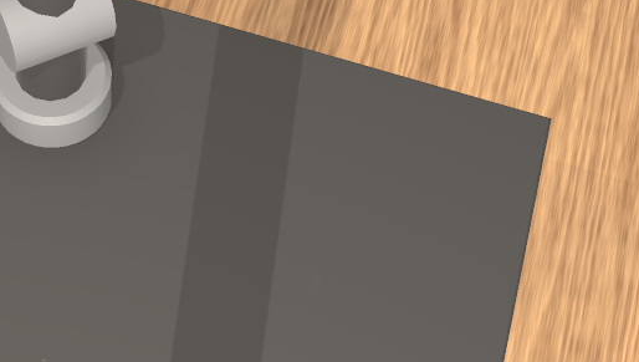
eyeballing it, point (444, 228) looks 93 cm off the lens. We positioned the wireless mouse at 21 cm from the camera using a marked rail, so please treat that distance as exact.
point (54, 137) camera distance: 84 cm.
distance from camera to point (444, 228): 87 cm.
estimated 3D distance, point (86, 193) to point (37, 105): 6 cm.
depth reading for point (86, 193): 85 cm.
